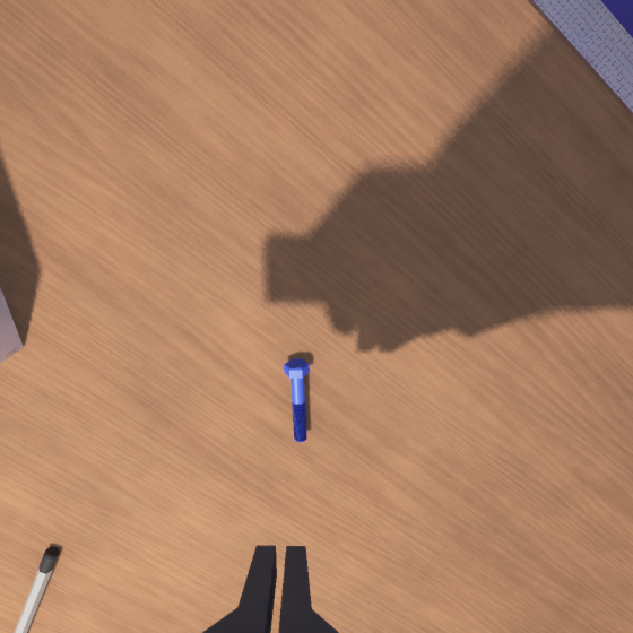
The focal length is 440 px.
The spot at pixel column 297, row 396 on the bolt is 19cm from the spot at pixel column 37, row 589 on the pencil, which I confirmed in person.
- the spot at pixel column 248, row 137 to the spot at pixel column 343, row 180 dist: 4cm.
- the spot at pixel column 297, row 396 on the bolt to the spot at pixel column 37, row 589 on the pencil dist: 19cm.
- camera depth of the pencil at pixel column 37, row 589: 24cm.
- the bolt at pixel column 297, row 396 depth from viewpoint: 19cm.
